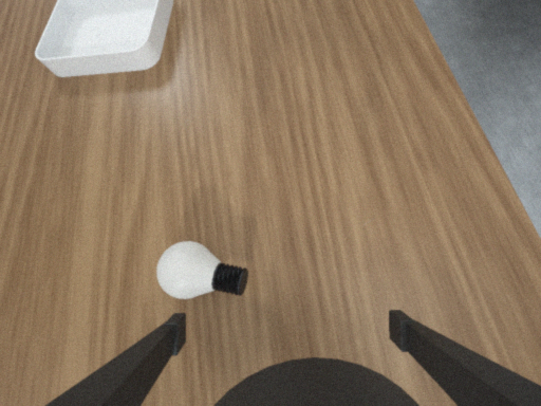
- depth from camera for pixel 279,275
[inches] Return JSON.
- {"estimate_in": 11}
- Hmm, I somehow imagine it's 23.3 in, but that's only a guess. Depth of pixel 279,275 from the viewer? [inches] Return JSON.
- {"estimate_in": 11}
